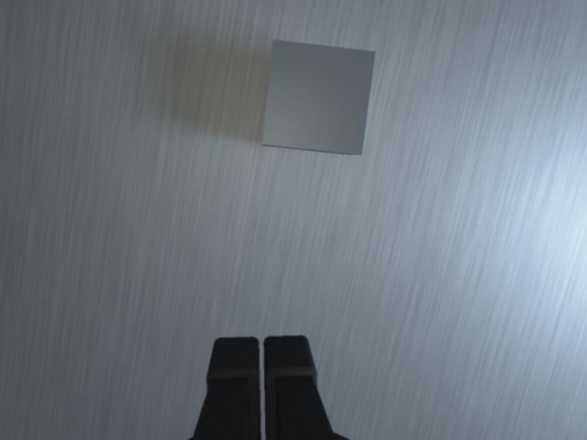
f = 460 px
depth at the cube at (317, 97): 14.7 centimeters
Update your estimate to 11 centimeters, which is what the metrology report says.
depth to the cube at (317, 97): 11 centimeters
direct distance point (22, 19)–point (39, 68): 1.4 centimeters
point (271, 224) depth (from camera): 13.8 centimeters
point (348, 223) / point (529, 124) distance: 6 centimeters
